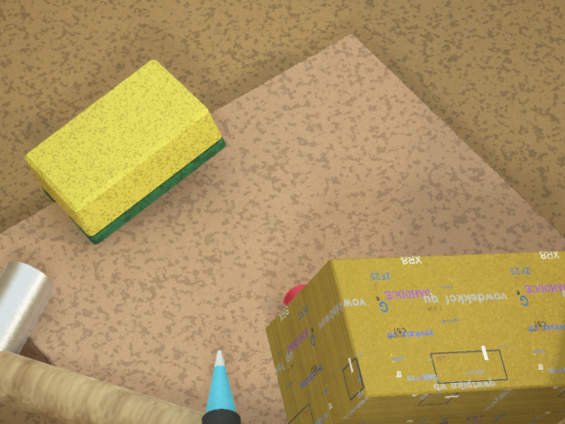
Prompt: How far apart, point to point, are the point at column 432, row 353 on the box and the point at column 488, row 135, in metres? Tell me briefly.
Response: Around 0.3 metres.

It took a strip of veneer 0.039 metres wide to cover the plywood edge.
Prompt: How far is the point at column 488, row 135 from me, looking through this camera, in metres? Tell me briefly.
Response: Maybe 1.6 metres.

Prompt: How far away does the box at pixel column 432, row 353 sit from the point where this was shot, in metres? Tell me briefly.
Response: 1.31 metres.

